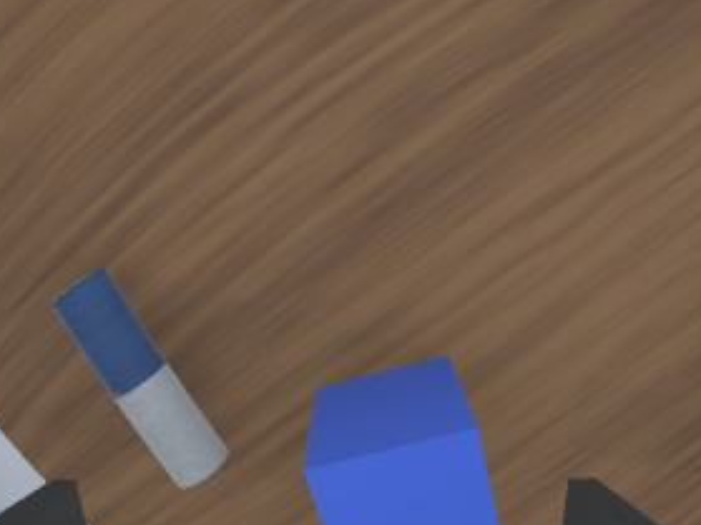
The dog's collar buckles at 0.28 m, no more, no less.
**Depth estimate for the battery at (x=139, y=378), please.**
About 0.125 m

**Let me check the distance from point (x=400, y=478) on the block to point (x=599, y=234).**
About 0.07 m

